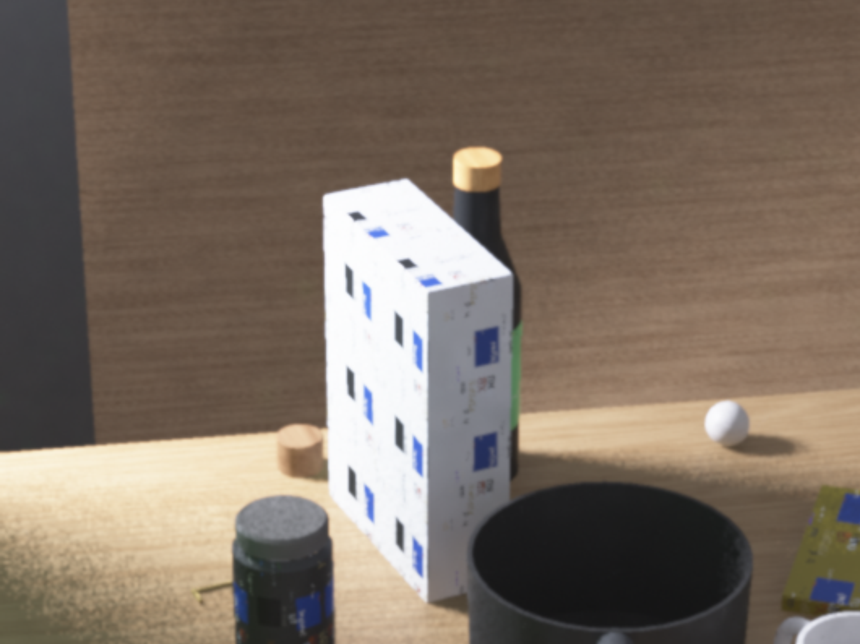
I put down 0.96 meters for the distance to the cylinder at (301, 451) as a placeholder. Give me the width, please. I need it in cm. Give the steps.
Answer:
Depth ≈ 204.5 cm
Edge pixels: (276, 451), (323, 451)
Size in the image = 323 - 276 = 47 px
Focal length ≈ 3040 px
Actual size = depth * size in the image / focal length = 204.5 * 47 / 3040 = 3.2 cm
